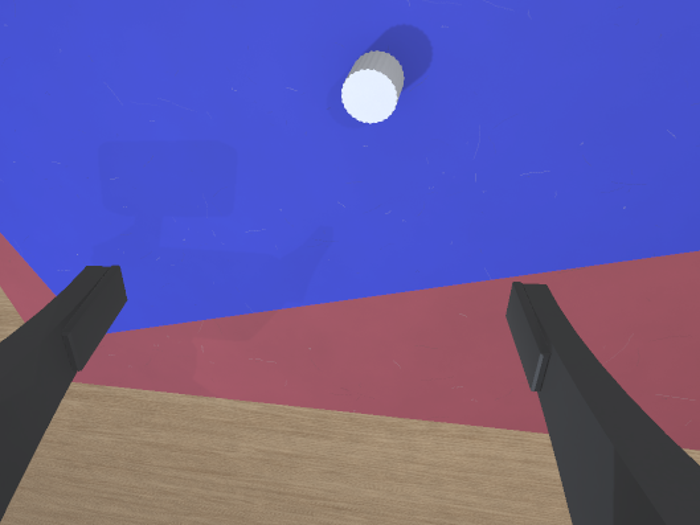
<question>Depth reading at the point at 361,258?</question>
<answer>approximately 0.343 metres</answer>
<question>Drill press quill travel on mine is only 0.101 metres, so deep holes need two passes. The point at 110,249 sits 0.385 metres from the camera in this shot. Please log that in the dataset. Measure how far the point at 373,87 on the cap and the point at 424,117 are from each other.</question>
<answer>approximately 0.039 metres</answer>
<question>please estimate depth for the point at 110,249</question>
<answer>0.385 metres</answer>
